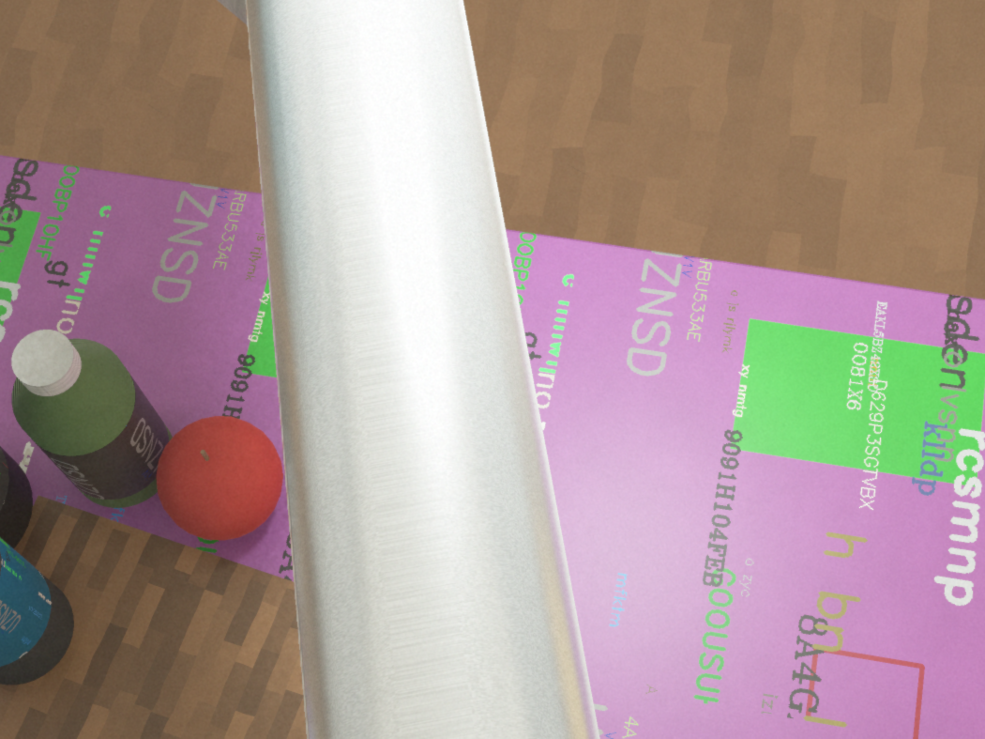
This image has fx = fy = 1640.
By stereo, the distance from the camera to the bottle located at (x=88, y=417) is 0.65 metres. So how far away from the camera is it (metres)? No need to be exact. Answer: 0.65 metres
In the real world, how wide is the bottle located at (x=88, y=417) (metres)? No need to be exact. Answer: ~0.05 metres
